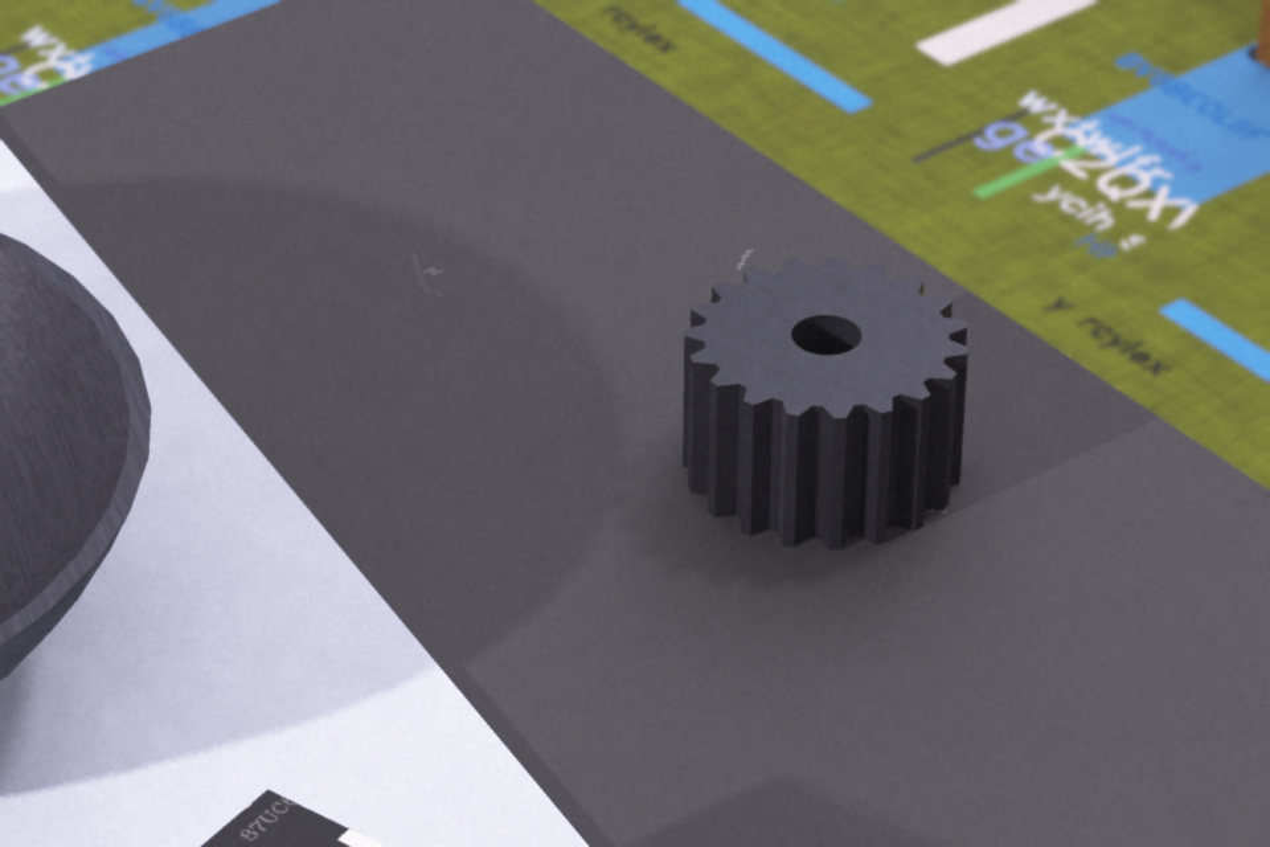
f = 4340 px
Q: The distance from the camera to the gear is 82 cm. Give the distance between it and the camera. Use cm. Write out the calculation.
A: Distance ≈ 82.0 cm (given)
Answer: 82.0 cm
